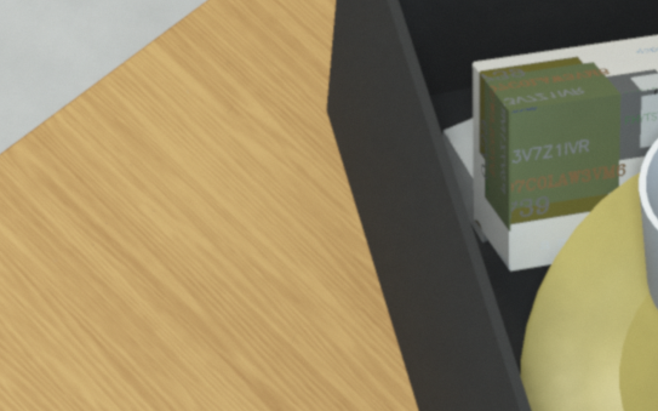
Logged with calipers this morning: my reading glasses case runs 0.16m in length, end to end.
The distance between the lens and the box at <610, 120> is 1.62m.
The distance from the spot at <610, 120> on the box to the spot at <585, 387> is 0.14m.
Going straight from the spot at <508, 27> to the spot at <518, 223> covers 0.15m.
